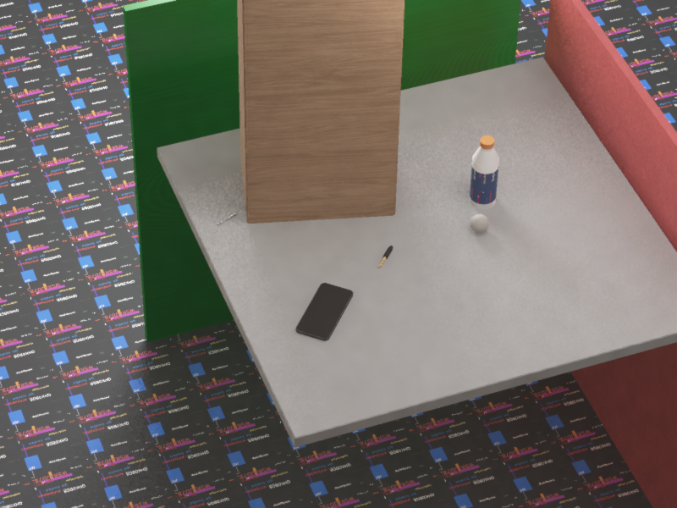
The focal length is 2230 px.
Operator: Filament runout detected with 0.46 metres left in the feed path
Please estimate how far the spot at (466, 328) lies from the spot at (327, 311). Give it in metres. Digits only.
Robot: 0.29
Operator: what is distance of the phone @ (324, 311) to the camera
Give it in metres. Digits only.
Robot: 4.56
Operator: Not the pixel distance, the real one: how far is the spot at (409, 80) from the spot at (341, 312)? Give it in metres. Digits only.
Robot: 0.92
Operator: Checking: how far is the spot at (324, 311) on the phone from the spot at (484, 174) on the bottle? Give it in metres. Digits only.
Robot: 0.47
